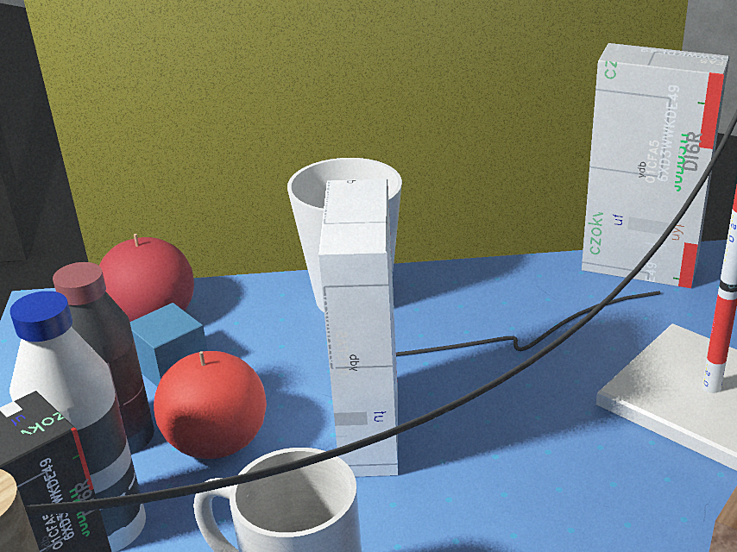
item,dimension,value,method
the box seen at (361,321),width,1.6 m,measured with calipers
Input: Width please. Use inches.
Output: 1.6 m can't be right. It looks like about 1.6 in.
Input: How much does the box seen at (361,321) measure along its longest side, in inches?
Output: 6.5 in
